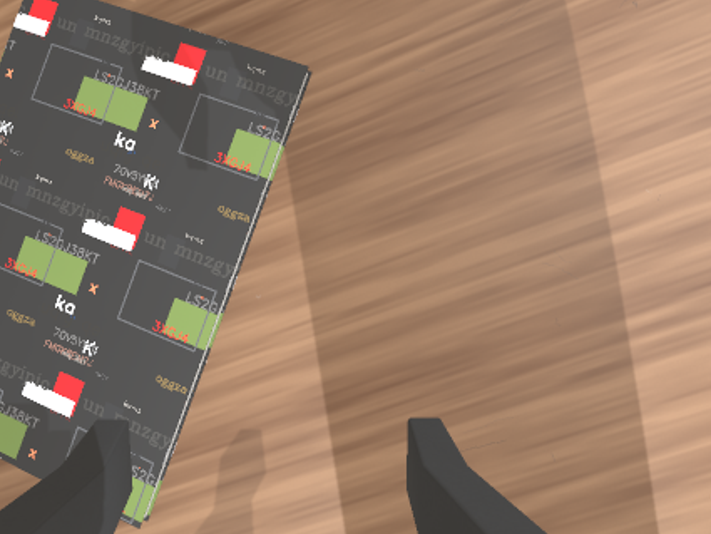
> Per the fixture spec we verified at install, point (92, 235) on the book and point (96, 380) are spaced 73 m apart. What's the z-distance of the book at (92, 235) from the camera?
about 331 mm
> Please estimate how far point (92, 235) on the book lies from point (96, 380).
73 m can't be right. It looks like about 73 mm.
